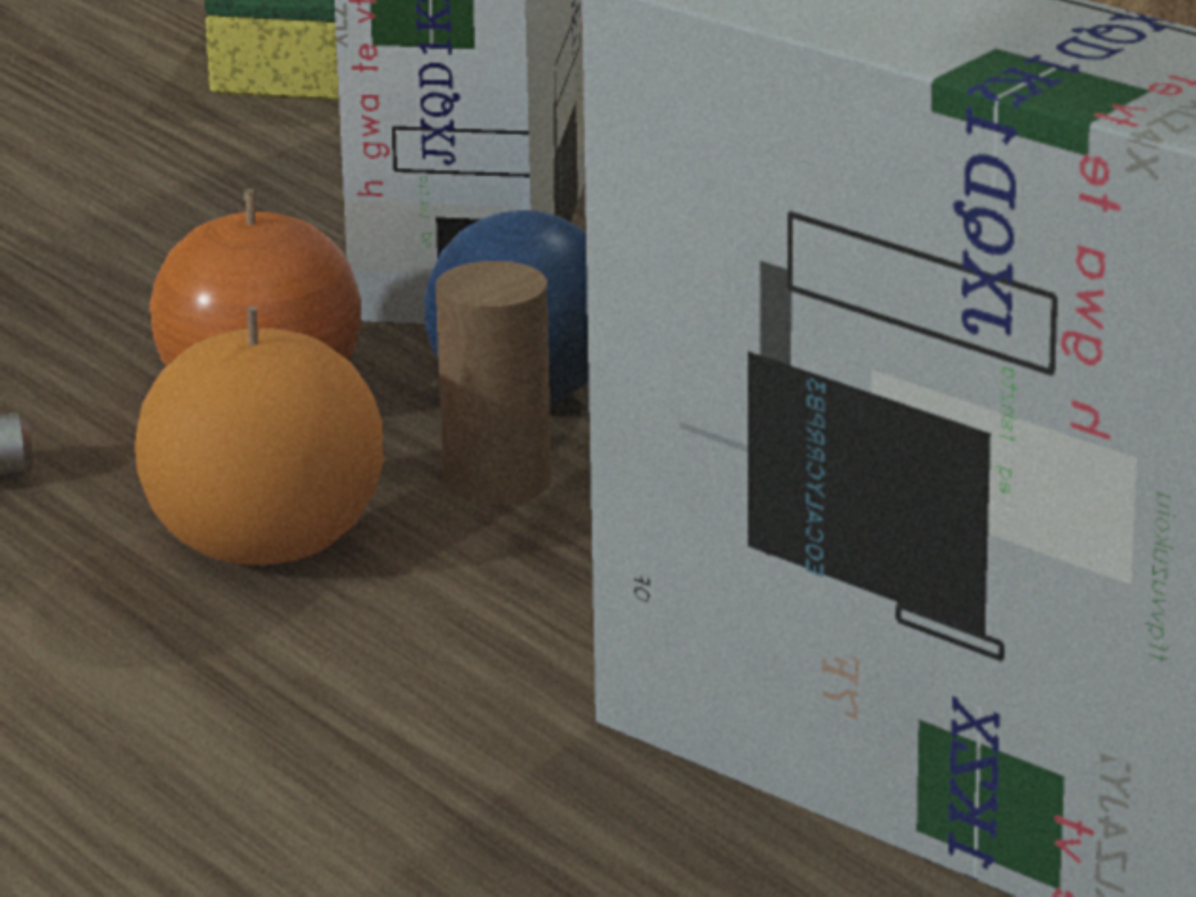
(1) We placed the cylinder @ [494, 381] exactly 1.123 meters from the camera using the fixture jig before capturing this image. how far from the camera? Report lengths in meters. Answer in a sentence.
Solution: Along the camera's viewing axis, the cylinder @ [494, 381] is 1.123 meters out.
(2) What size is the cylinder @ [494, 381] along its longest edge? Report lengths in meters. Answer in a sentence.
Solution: Along its longest axis, the cylinder @ [494, 381] measures 0.069 meters.
